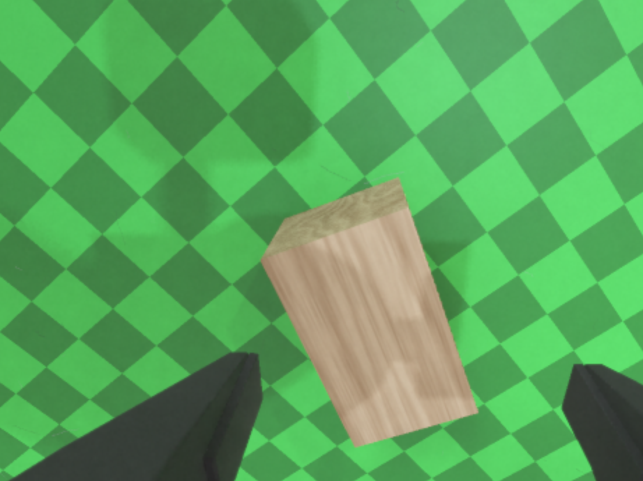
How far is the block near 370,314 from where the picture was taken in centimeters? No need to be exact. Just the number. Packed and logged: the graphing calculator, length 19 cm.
15
